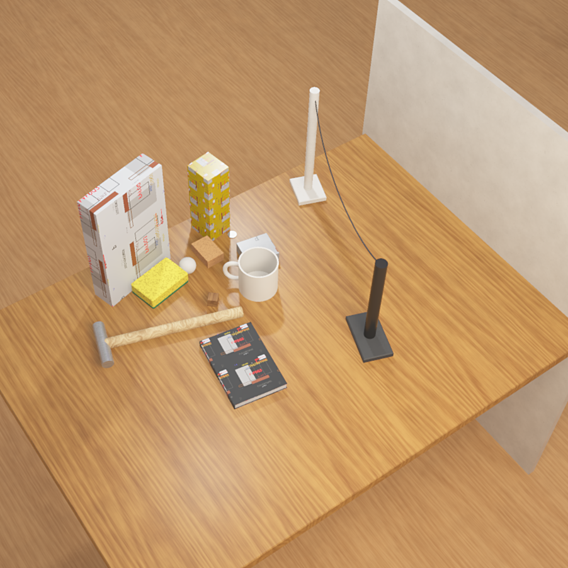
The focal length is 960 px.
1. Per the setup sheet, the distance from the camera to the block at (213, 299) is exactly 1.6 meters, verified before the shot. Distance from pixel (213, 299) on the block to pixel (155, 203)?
It comes to 0.19 meters.
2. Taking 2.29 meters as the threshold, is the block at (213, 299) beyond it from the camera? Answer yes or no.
no
